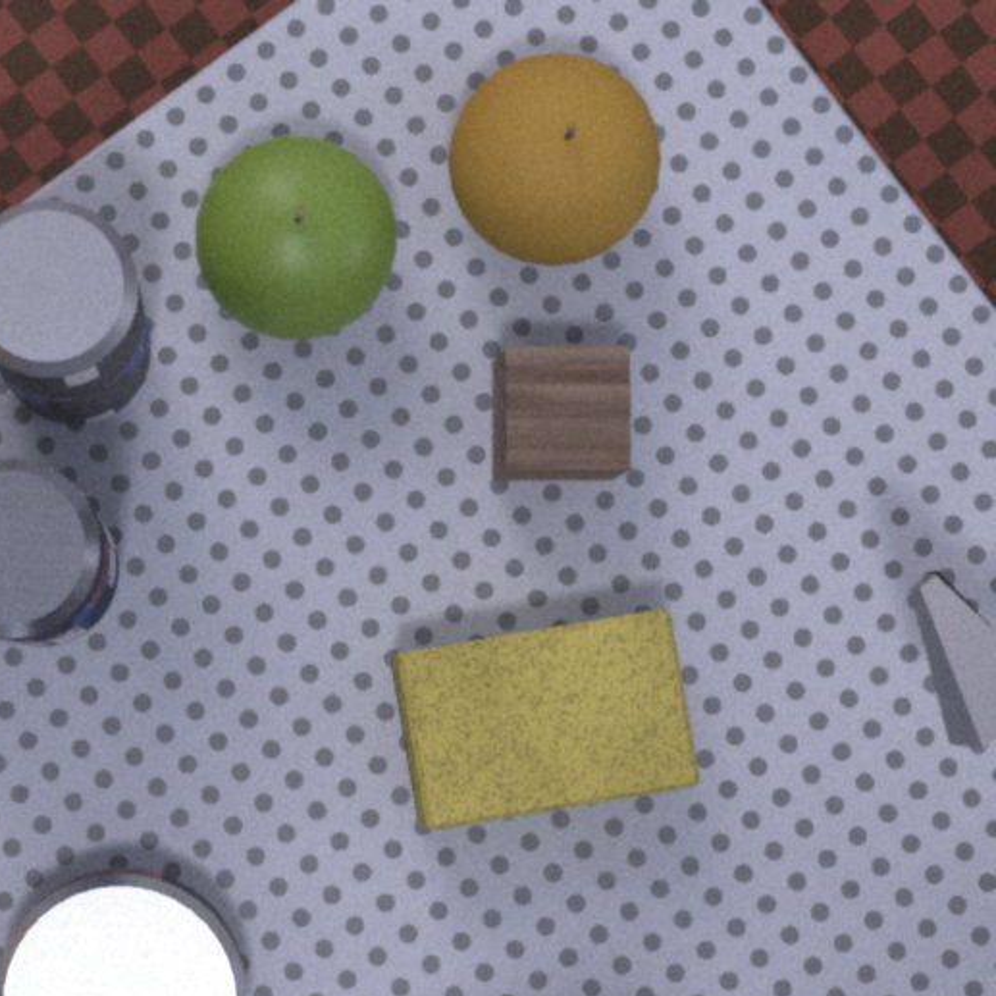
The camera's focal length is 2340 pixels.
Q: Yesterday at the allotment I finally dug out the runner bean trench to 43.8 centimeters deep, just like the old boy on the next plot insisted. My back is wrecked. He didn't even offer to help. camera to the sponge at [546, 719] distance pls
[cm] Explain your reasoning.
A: Actual size ~ 5.9 cm
Edges: (530, 633), (559, 808)
Size in the image = sqrt((559 - 530)**2 + (808 - 633)**2) = 177 px
Distance from the camera = focal length * actual size / size in the image = 2340 * 5.9 / 177 = 78.0 cm
